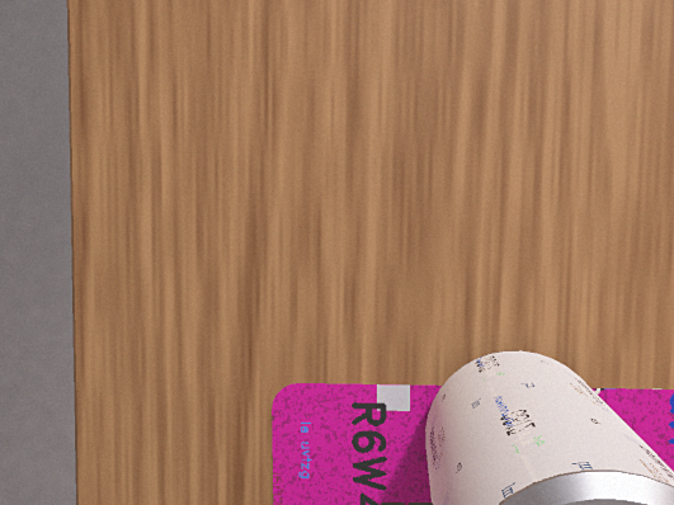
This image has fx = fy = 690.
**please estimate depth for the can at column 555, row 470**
About 14.9 centimetres.

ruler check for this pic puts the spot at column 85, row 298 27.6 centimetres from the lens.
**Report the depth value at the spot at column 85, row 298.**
27.6 centimetres.

